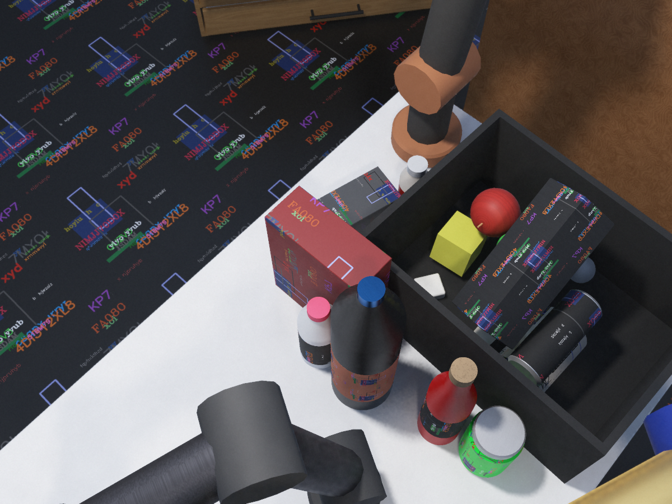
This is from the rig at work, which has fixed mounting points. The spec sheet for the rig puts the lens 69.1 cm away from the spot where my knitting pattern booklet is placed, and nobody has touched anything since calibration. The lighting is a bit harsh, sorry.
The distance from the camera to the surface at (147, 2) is 230.8 cm.
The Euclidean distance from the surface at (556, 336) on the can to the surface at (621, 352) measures 19.2 cm.
